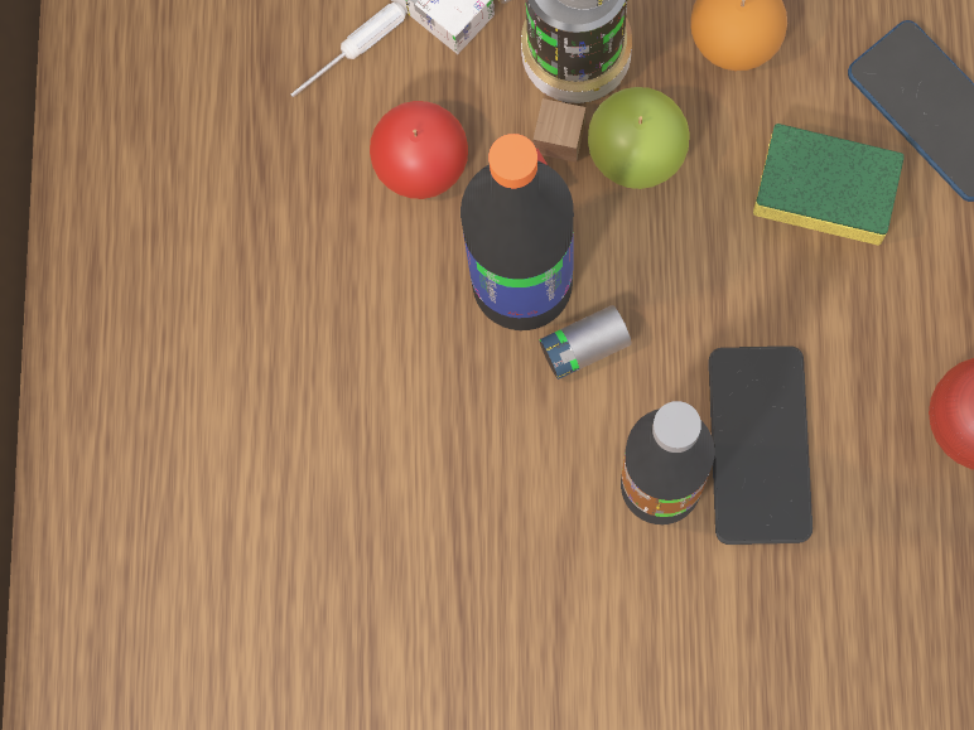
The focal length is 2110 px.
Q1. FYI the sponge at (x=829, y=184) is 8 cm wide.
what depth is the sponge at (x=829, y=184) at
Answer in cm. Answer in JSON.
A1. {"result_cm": 179}

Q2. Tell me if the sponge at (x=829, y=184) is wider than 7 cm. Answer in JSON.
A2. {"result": true}

